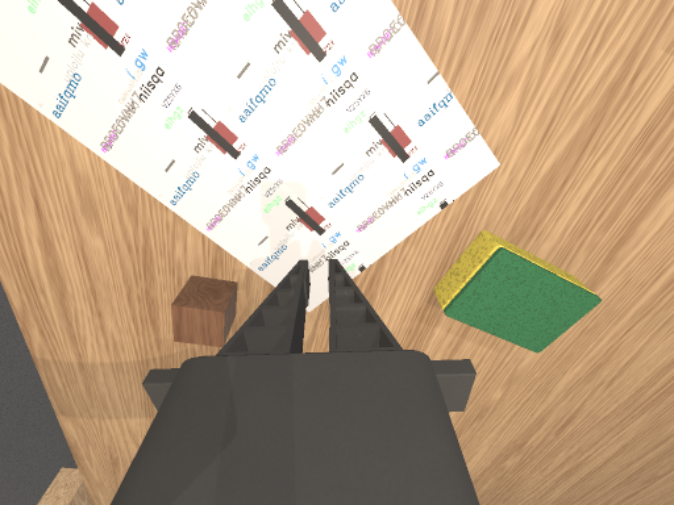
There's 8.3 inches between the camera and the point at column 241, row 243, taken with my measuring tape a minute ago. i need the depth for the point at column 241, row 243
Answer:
Depth: 8.3 inches.
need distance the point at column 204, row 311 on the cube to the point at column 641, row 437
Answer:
I get 19.7 inches.
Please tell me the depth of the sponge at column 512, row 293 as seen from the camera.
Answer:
The camera is 7.9 inches from the sponge at column 512, row 293.
